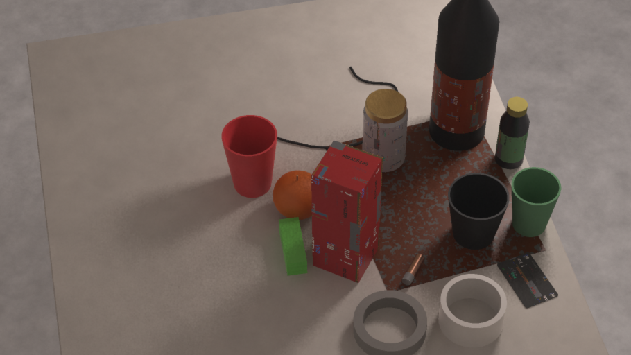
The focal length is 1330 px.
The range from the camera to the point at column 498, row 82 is 3.16 m.
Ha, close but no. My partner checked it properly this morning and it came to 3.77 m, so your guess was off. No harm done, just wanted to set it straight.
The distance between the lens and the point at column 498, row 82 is 3.77 m.
